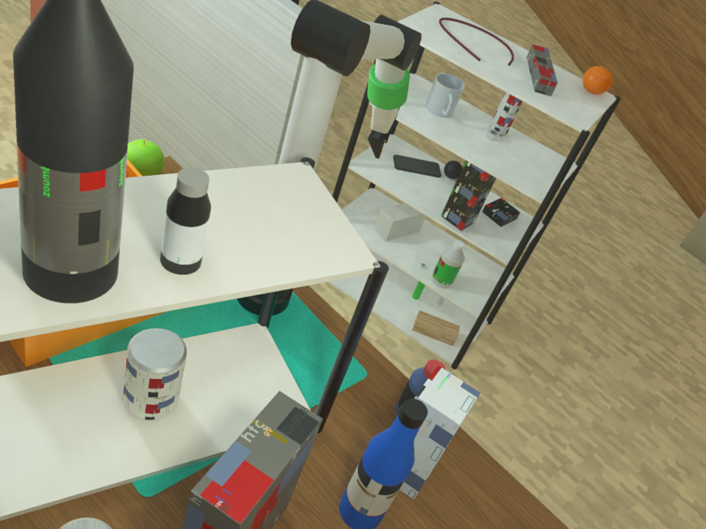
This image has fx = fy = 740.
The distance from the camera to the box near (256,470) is 29.9 inches.
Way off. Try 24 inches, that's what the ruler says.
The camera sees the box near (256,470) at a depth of 24 inches.
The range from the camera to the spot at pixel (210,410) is 32.6 inches.
